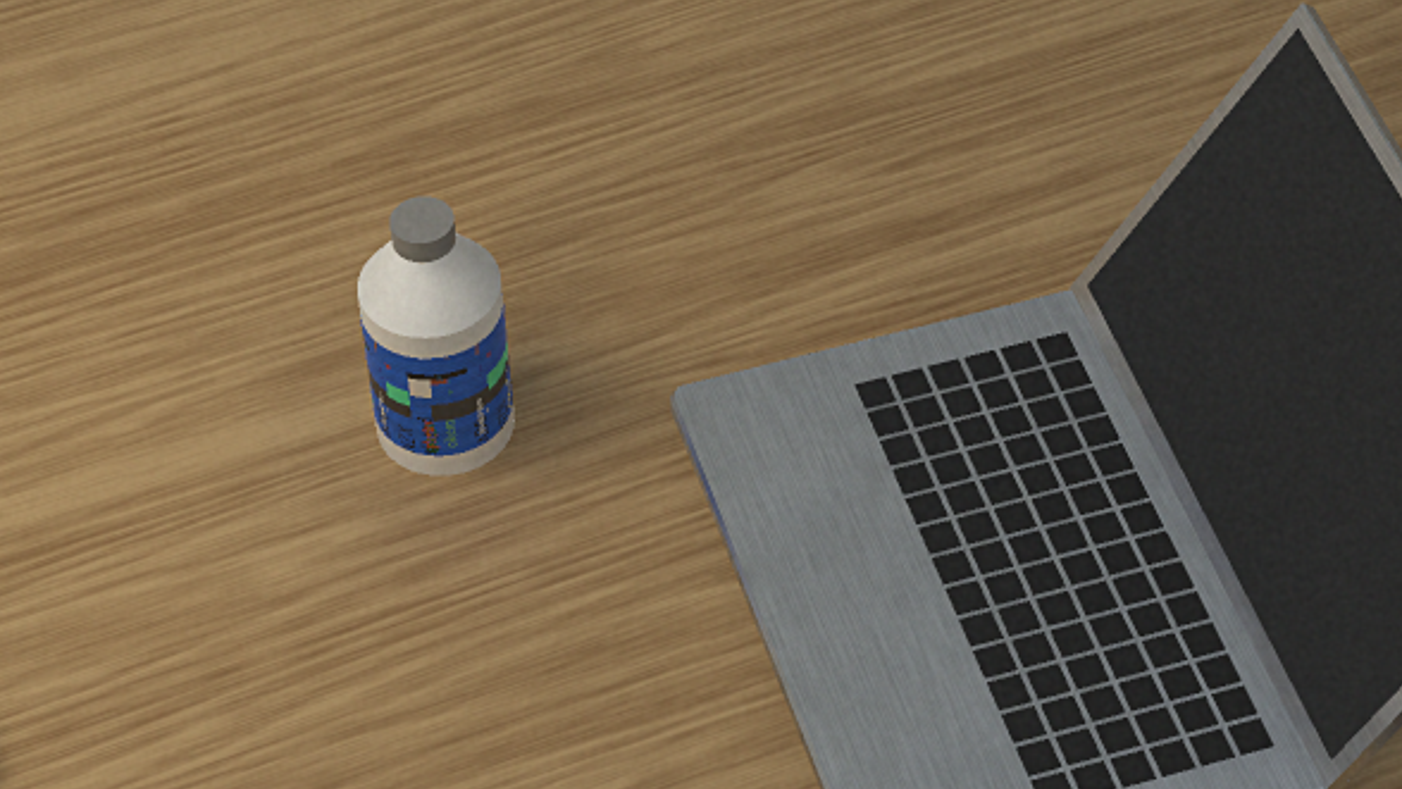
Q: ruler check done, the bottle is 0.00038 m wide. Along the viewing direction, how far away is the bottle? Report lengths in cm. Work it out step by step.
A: 0.00038 m can't be right, so I'll go by the picture.
Physical size ≈ 6.5 cm
Endpoints: (366, 344), (503, 327)
Size in pixels = √((503 − 366)² + (344 − 327)²) = 138 px
Focal length ≈ 3640 px
Depth = focal length × physical size / size in pixels = 3640 × 6.5 / 138 = 171.4 cm
